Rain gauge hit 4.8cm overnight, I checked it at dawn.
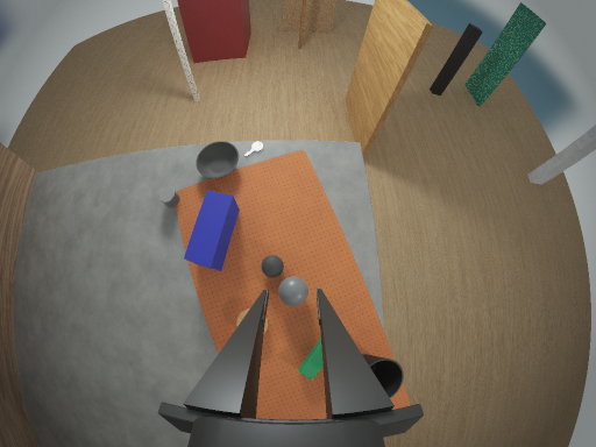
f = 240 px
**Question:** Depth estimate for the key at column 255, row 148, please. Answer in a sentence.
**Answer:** The key at column 255, row 148 sits 54.5cm from the camera.

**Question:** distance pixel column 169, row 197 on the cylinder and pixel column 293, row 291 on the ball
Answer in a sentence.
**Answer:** Measured point to point, pixel column 169, row 197 on the cylinder and pixel column 293, row 291 on the ball are 32.5cm apart.

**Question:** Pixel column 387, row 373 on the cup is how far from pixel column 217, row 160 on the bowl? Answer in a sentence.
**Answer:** Pixel column 217, row 160 on the bowl and pixel column 387, row 373 on the cup are 58.2cm apart.

